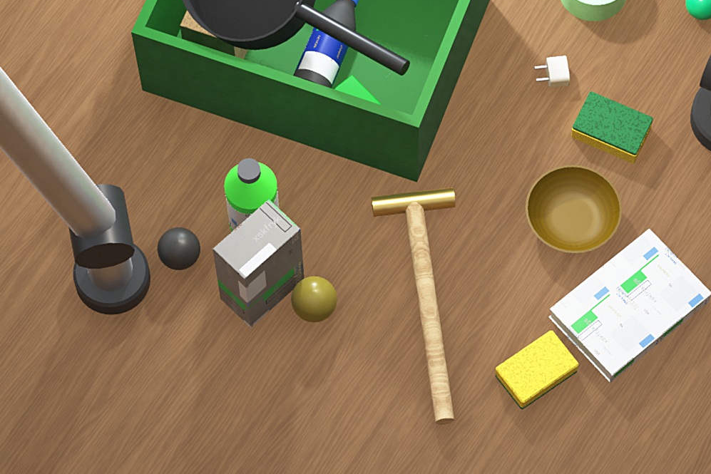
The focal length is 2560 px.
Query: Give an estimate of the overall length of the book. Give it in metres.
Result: 0.18 m
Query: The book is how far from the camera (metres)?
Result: 3.37 m
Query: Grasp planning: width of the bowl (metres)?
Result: 0.13 m
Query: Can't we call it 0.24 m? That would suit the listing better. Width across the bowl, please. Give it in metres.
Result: 0.13 m
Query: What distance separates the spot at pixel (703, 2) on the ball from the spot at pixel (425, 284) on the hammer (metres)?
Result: 0.56 m
